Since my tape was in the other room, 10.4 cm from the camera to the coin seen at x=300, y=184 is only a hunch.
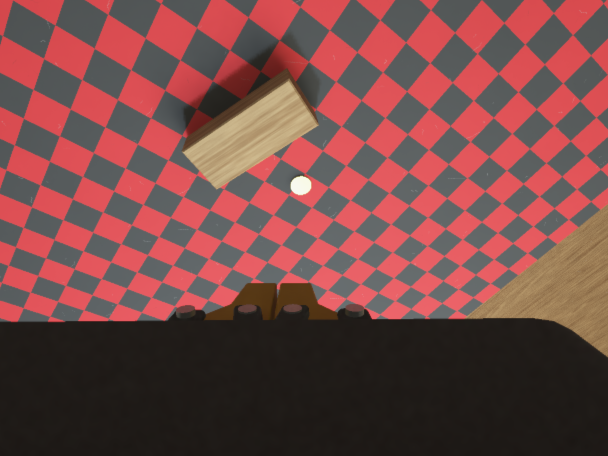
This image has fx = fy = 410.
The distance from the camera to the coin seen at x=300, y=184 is 36.9 cm.
